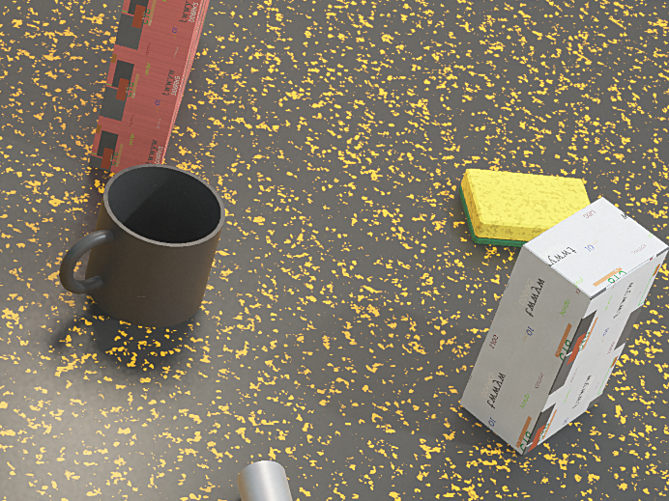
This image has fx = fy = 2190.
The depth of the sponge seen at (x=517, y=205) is 1.7 metres.
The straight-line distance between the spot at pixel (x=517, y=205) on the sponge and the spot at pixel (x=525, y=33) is 0.3 metres.
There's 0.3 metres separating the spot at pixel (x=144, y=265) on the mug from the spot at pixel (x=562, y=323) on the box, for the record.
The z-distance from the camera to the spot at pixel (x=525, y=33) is 2 metres.
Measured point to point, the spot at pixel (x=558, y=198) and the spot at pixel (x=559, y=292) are 0.3 metres apart.
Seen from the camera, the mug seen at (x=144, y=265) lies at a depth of 1.6 metres.
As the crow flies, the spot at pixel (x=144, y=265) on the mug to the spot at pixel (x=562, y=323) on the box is 0.3 metres.
